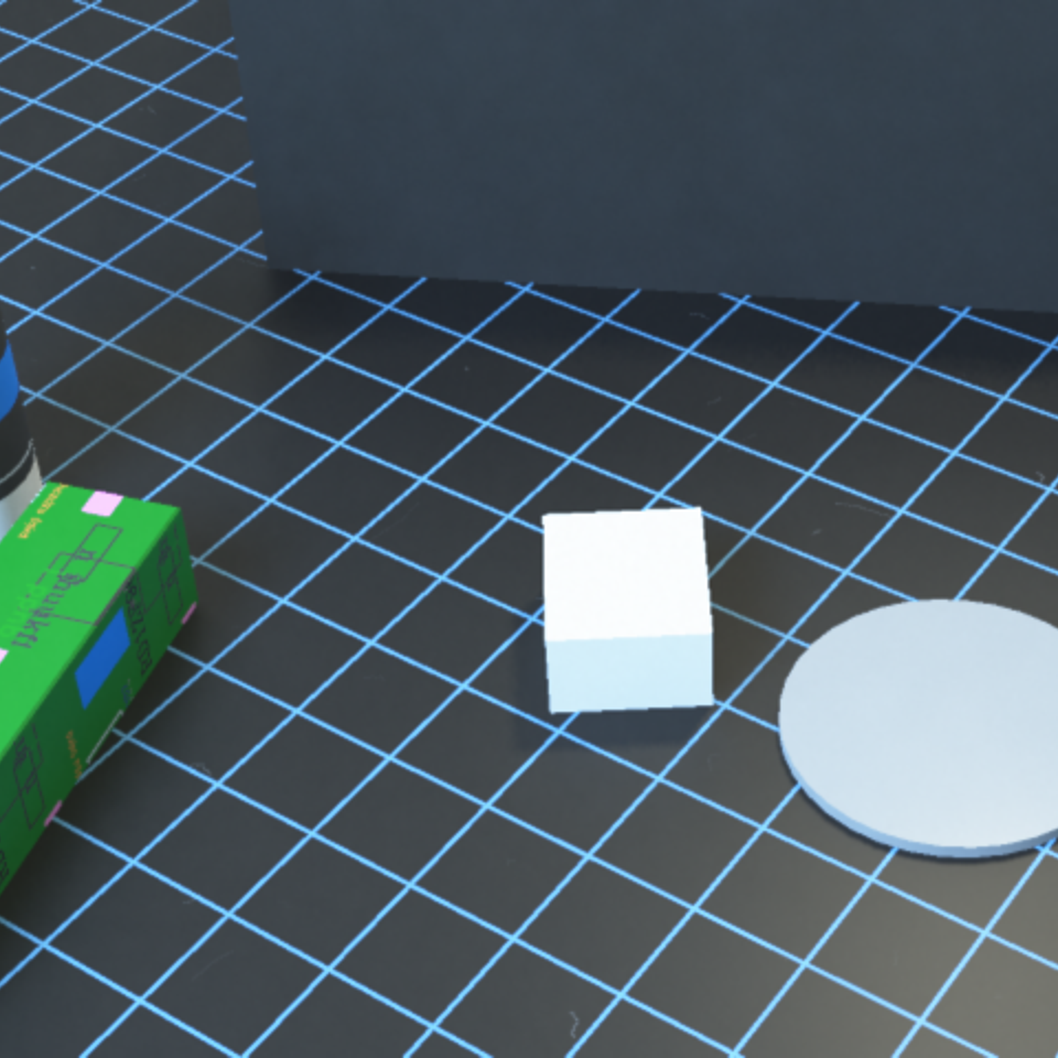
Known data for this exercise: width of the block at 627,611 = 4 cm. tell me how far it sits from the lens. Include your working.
Actual size ≈ 4.0 cm, as given
Endpoints: (544, 614), (707, 606)
Apparent size = √((707 - 544)² + (614 - 606)²) = 163 px
Focal length ≈ 2490 px
Distance = focal length × actual size / apparent size = 2490 × 4.0 / 163 = 61.1 cm
